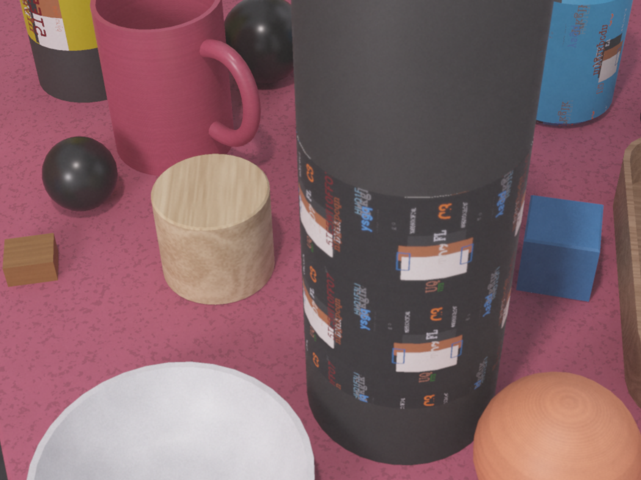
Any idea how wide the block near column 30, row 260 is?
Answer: Something like 29 mm.
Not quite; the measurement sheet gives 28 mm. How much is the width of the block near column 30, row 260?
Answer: No need to estimate: it's 28 mm.
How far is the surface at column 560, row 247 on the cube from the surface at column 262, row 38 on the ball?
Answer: Straight line: 230 mm.
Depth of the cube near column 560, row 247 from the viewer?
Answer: Depth: 485 mm.
